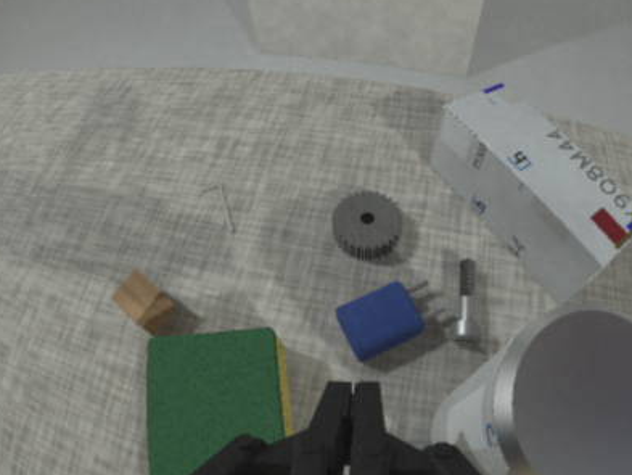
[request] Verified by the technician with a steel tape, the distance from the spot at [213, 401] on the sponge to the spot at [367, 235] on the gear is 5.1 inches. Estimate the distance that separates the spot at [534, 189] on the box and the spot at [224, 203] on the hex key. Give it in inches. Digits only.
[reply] 7.9
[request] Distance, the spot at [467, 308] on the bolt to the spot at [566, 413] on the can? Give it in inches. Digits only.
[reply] 5.1
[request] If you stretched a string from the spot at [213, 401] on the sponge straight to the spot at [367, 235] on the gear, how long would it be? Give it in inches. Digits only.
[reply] 5.1
